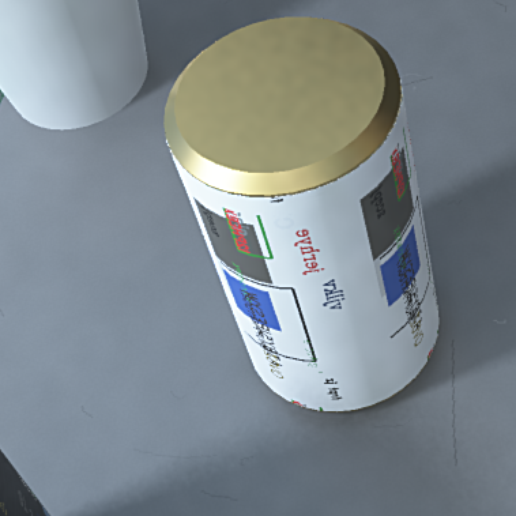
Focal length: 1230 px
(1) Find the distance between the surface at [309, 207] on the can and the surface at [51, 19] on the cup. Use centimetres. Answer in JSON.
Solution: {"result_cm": 17.7}
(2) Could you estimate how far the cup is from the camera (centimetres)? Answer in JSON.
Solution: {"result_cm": 45.4}
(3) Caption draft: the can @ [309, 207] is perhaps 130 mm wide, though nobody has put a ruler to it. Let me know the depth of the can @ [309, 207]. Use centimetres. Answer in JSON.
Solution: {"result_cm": 32.1}
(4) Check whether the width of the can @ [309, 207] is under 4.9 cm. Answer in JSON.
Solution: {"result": false}
